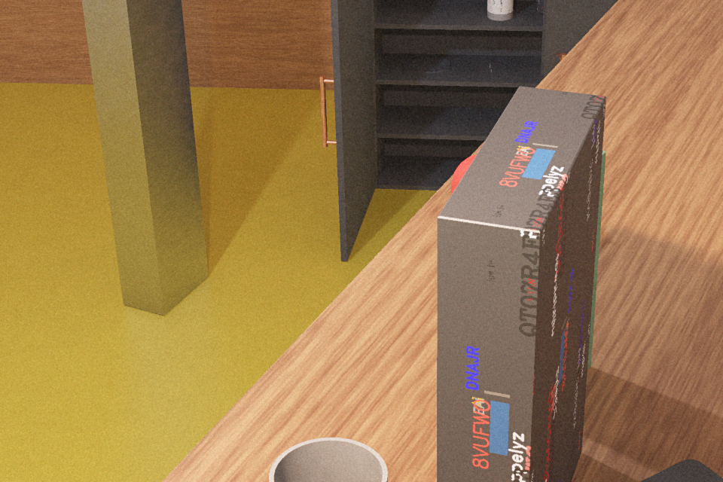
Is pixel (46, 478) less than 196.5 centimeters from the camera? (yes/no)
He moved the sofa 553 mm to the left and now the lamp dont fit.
no
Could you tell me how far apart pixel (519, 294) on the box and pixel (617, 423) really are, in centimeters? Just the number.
33.8
